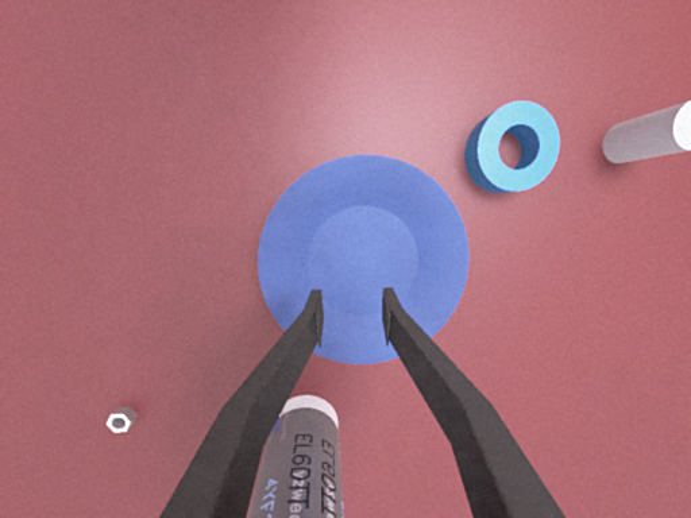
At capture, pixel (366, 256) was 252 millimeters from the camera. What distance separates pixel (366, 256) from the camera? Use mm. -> 252 millimeters
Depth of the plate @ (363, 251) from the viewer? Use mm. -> 251 millimeters
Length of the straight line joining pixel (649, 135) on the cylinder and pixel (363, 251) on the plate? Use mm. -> 255 millimeters
